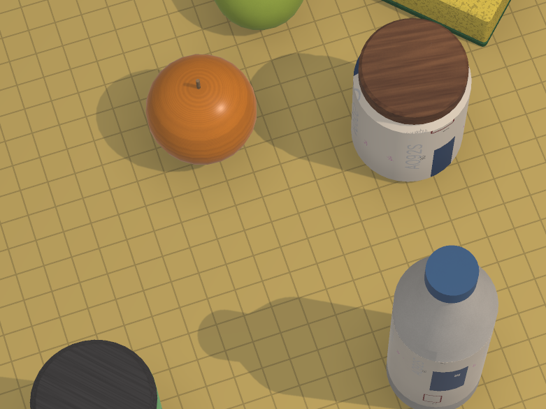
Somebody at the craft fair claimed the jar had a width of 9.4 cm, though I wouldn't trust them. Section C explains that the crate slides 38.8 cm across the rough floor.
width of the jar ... 7.3 cm
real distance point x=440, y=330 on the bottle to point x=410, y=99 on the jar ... 17 cm
